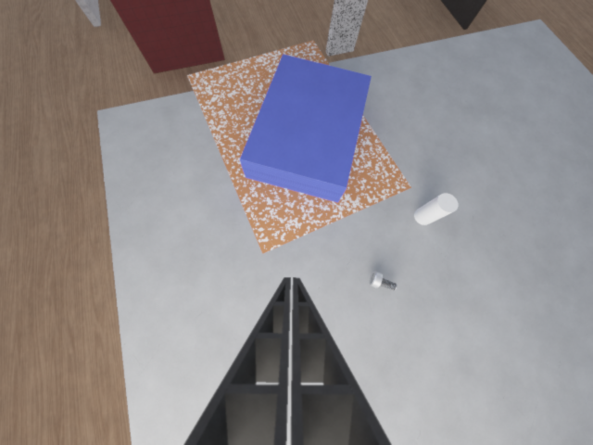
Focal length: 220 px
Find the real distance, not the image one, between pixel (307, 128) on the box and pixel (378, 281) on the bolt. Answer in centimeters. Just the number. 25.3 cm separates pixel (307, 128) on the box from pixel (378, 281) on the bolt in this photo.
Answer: 25.3
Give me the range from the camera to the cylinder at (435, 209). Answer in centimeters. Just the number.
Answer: 32.2
